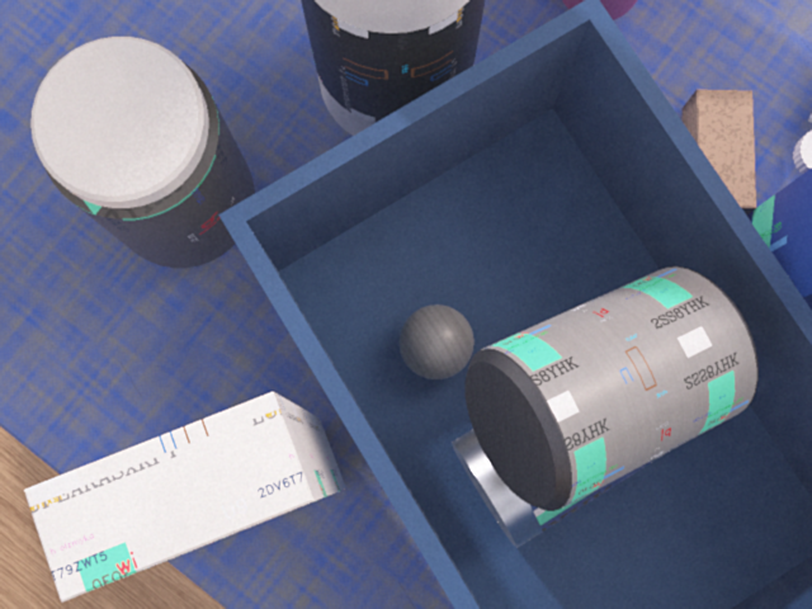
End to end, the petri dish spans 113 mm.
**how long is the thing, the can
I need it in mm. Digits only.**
126

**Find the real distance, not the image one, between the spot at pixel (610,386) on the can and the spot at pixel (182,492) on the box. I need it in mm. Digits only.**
172

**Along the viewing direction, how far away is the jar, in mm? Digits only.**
434

